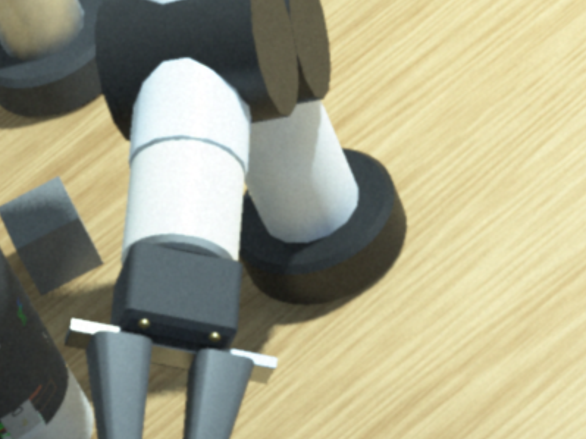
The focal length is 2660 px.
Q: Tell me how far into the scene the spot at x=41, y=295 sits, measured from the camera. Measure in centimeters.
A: 162 cm
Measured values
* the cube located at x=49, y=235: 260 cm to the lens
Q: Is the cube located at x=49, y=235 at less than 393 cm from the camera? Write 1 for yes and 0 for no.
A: 1
